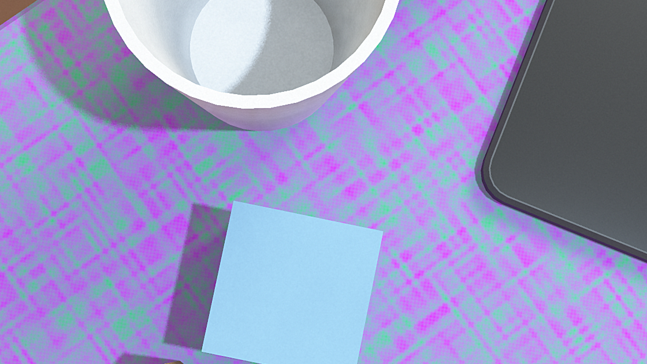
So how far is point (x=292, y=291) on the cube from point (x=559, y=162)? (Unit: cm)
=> 9.5 cm.
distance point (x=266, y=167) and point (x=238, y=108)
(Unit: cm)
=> 9.7 cm.
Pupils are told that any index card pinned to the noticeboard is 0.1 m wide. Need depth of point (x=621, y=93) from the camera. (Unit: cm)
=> 39.3 cm.
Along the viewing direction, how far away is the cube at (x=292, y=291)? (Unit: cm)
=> 35.1 cm.
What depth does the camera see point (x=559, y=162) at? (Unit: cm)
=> 39 cm.
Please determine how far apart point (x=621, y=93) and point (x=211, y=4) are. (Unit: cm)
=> 12.7 cm.
